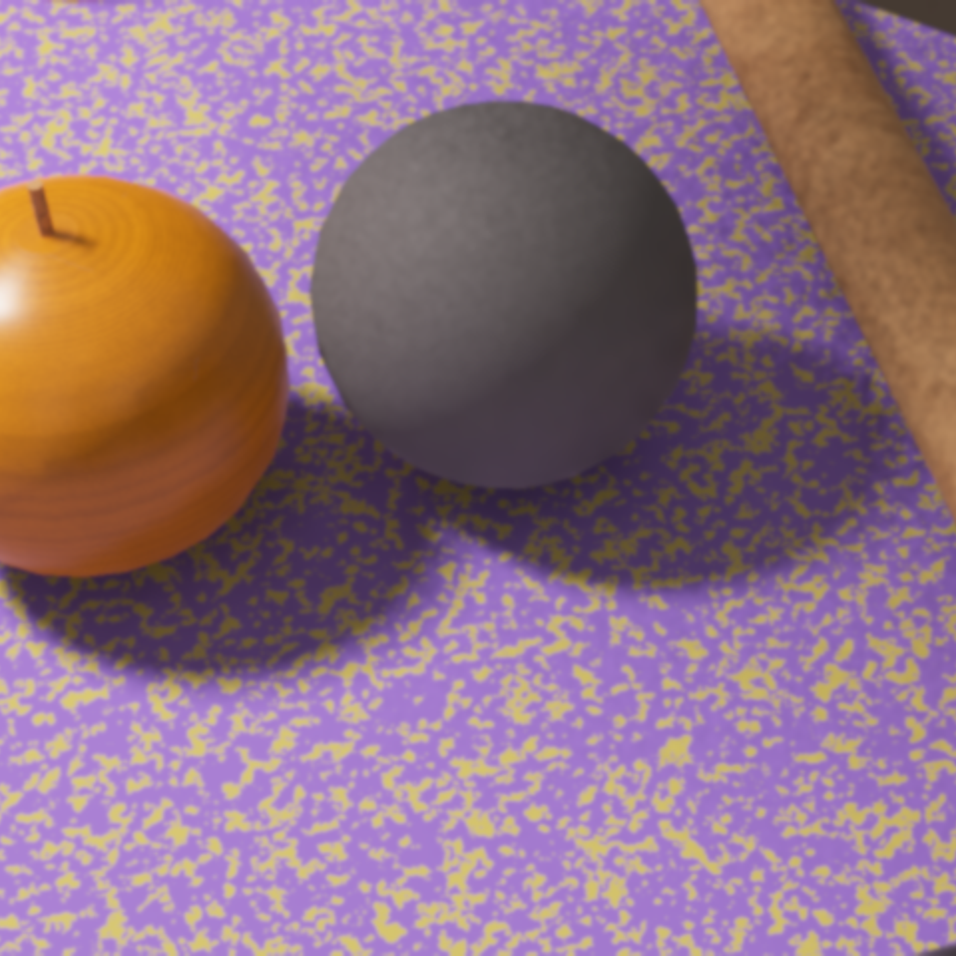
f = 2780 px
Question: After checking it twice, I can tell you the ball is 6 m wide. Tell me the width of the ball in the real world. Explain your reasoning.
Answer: 6 m can't be right, so I'll go by the picture.
Depth ≈ 46.7 cm
Edge pixels: (367, 156), (642, 430)
Apparent size = sqrt((642 - 367)^2 + (430 - 156)^2) = 388 px
Physical size = depth * apparent size / focal length = 46.7 * 388 / 2780 = 6.5 cm
